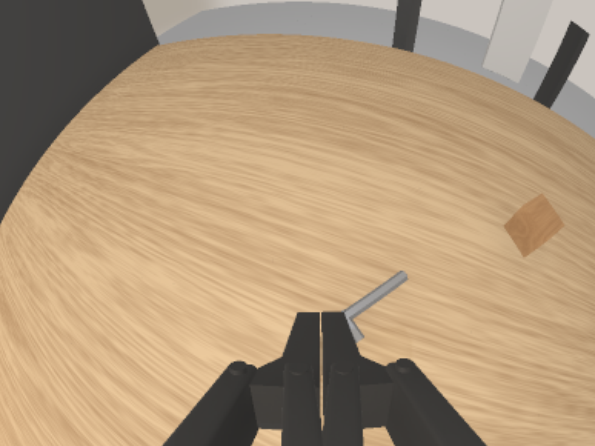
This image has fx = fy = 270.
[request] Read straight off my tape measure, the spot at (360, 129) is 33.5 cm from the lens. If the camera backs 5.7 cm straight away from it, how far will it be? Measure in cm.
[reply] Going by the figure you gave, it's 39.2 cm.
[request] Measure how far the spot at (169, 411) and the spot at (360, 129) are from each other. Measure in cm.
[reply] Straight line: 39.1 cm.
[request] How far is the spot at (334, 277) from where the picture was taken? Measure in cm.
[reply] That's 23.9 cm.
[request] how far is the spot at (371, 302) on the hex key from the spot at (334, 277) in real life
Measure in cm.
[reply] Straight line: 4.2 cm.
